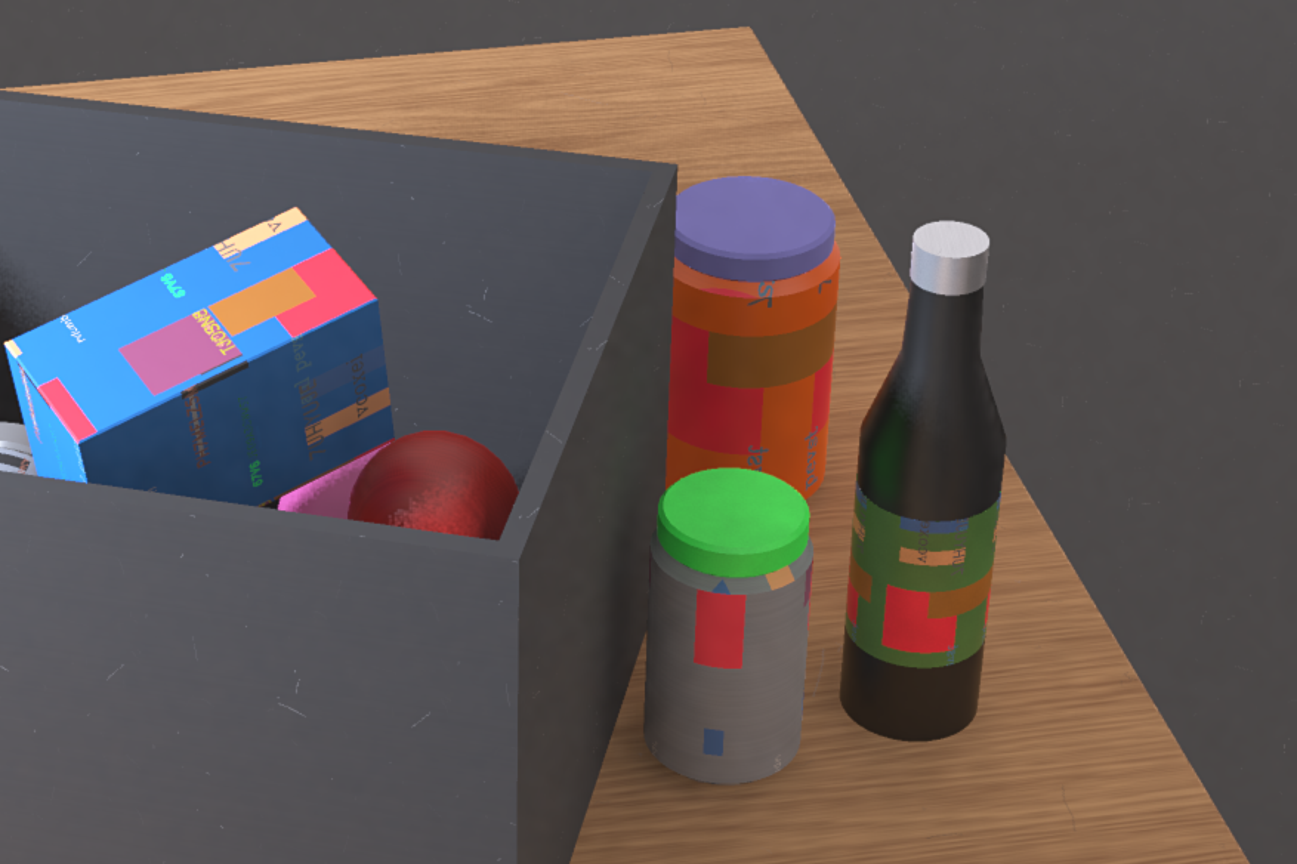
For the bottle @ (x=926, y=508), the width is 58 millimetres.
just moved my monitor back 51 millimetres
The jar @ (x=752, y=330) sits 1398 millimetres from the camera.
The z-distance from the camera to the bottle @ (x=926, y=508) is 1251 millimetres.
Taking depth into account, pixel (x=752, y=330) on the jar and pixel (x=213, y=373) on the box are 352 millimetres apart.
